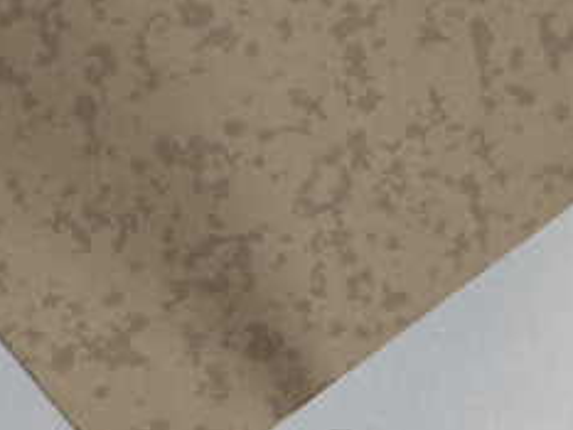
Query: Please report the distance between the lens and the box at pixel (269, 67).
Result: About 4.9 in.
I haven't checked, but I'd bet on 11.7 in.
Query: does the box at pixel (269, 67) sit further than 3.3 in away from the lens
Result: Yep.
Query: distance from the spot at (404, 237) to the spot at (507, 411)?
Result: About 2.8 in.
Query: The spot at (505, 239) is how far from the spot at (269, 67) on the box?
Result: About 1.5 in.
